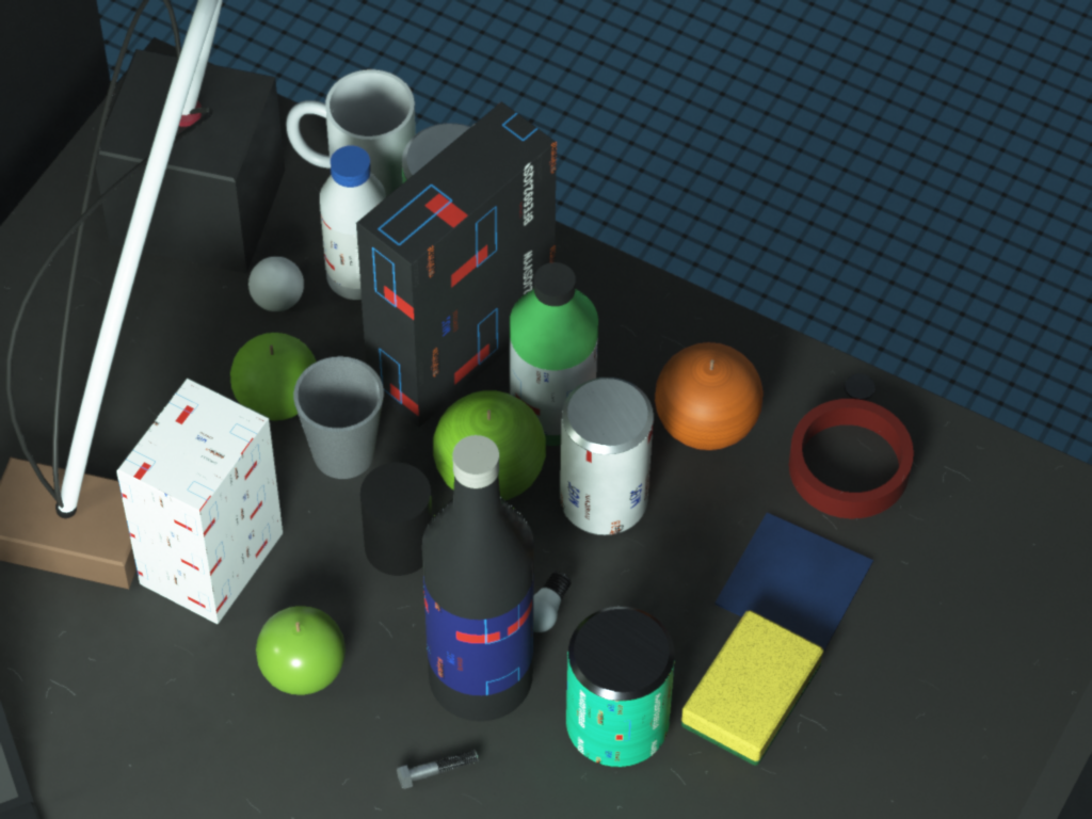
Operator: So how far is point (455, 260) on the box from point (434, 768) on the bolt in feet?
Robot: 1.2
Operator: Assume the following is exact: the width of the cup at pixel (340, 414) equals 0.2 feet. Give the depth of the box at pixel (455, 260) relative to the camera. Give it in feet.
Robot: 7.8
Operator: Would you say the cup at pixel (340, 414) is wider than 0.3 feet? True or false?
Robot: false
